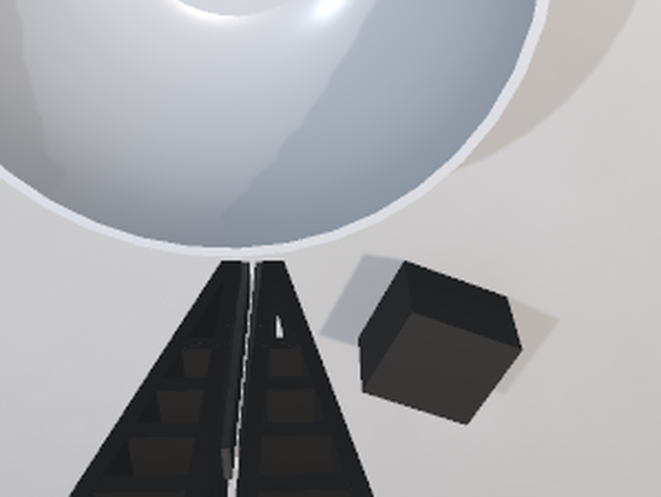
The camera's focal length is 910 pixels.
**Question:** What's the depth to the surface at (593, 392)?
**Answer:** Approximately 372mm.

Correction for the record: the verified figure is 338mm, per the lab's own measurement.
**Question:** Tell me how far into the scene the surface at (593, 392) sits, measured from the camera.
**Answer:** 338mm.

